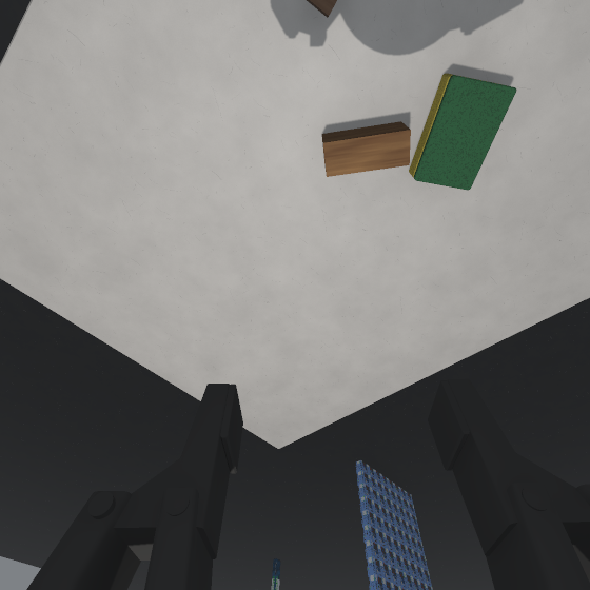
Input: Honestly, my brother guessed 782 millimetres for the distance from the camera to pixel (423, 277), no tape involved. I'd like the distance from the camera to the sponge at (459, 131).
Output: The distance between the lens and the sponge at (459, 131) is 330 millimetres.
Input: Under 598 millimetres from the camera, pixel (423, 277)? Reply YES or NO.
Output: YES
